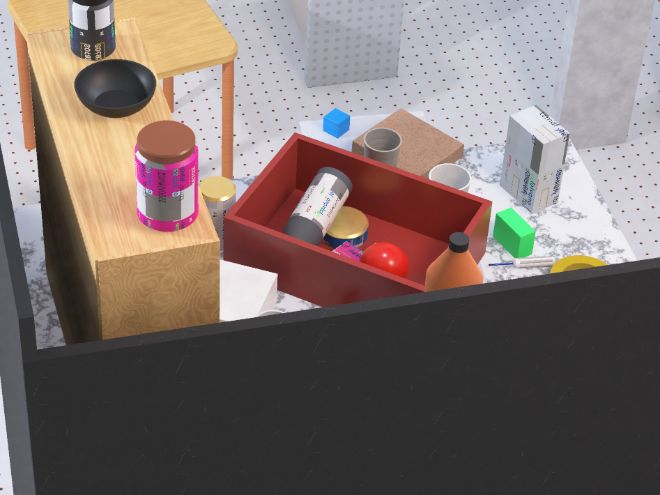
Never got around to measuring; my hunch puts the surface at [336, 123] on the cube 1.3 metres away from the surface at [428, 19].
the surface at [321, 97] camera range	4.8 metres
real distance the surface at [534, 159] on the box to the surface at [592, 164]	1.5 metres
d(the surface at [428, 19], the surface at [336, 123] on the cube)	1.8 metres
